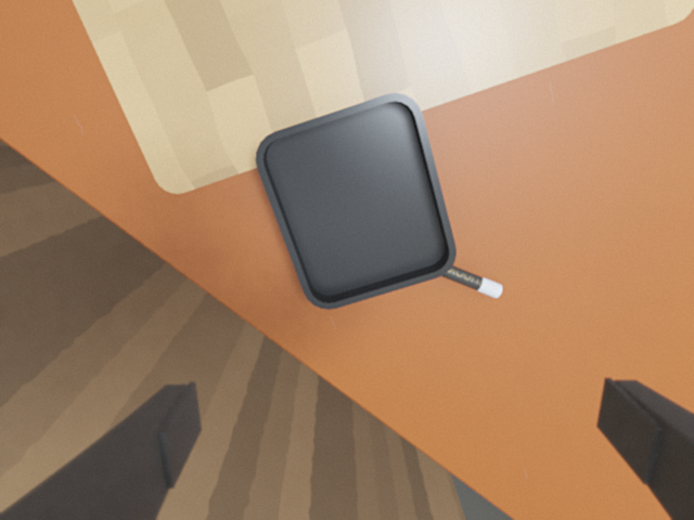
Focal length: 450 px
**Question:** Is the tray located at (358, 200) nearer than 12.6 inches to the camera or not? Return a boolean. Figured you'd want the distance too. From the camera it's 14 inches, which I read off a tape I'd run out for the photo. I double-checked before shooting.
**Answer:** false

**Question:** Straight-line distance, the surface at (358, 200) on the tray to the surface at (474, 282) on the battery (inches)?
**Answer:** 4.6 inches

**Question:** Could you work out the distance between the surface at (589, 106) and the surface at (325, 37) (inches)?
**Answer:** 8.1 inches

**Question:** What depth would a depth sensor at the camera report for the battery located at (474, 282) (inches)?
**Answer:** 14.6 inches

